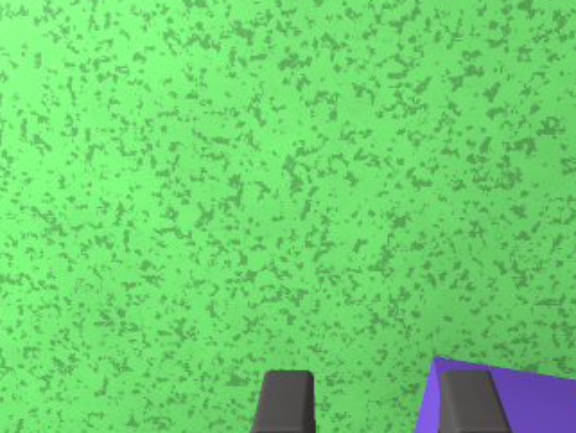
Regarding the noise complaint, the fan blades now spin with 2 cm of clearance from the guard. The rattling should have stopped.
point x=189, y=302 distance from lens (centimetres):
30.4
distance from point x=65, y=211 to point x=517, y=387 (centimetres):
20.3
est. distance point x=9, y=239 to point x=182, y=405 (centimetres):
10.6
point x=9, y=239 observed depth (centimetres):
30.2
